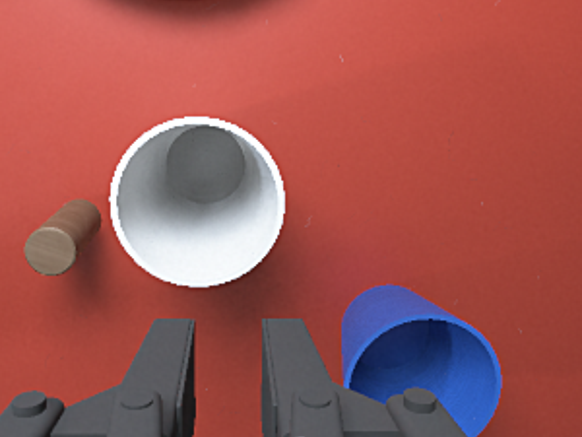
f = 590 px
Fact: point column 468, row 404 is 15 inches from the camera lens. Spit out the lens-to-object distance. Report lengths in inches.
15

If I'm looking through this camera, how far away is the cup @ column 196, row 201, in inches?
15.4

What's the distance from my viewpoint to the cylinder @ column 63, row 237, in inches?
12.6

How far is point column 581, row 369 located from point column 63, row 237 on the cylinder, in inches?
14.9

